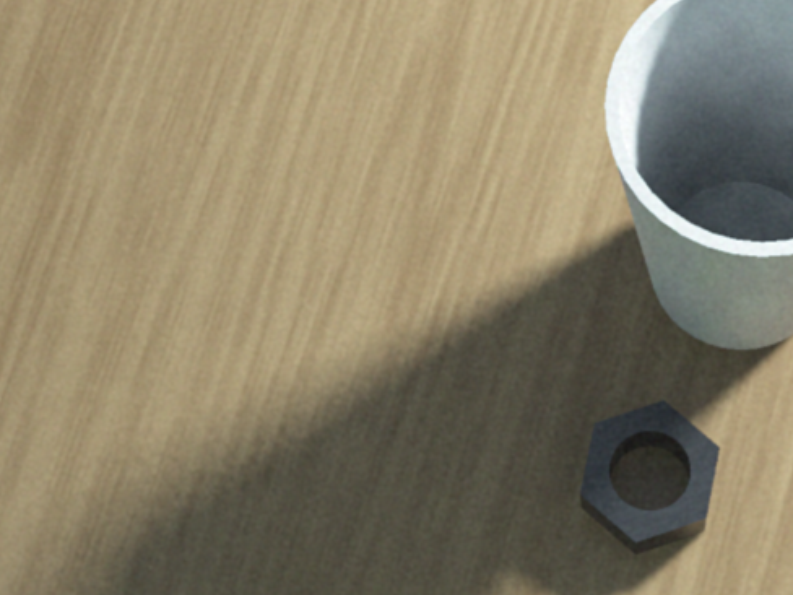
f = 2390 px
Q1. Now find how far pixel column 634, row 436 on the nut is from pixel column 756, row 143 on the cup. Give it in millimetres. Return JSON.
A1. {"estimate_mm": 81}

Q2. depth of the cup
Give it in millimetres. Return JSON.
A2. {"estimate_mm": 611}

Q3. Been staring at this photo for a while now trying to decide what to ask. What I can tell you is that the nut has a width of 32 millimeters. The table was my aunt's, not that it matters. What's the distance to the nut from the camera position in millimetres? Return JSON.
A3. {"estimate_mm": 609}

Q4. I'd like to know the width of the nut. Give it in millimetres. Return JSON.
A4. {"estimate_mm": 32}

